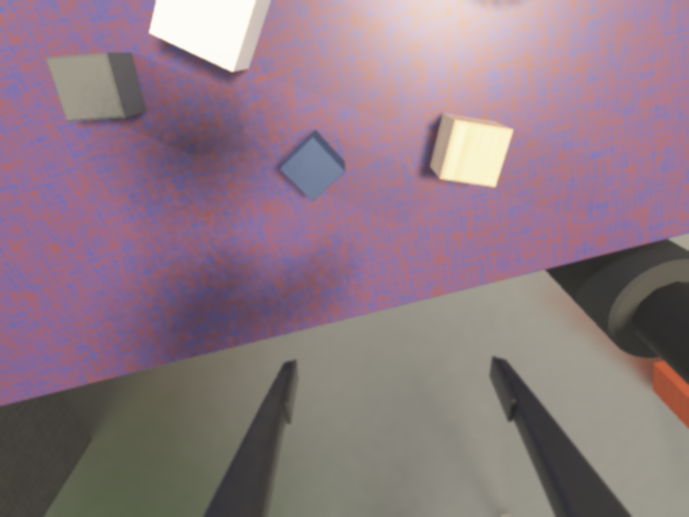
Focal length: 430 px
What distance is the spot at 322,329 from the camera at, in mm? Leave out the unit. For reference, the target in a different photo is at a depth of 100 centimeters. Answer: 1393
